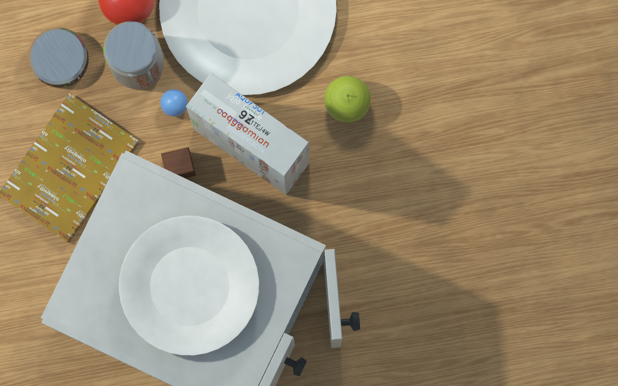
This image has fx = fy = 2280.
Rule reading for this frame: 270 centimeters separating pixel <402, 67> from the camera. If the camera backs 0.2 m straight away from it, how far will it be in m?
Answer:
2.9
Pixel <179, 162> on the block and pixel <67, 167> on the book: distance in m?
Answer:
0.14
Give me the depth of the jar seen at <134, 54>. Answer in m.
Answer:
2.59
